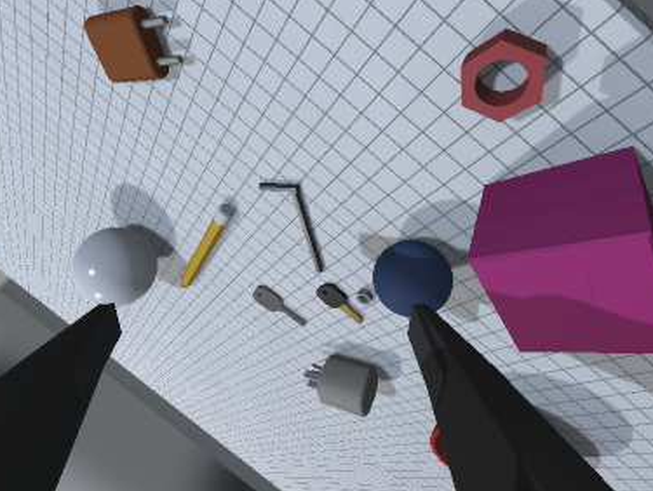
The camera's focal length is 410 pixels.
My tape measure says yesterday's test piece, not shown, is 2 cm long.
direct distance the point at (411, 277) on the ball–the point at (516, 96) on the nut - 8.9 cm
